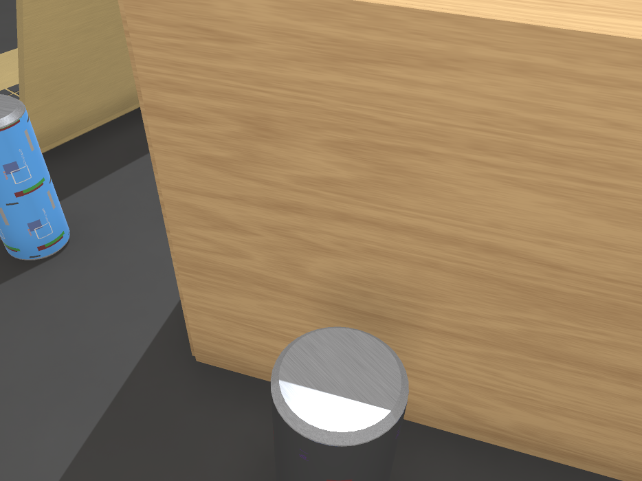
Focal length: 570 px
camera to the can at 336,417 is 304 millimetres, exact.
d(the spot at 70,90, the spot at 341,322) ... 483 millimetres
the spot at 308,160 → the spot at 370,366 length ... 125 millimetres
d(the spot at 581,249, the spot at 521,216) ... 39 millimetres
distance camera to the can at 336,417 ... 304 millimetres
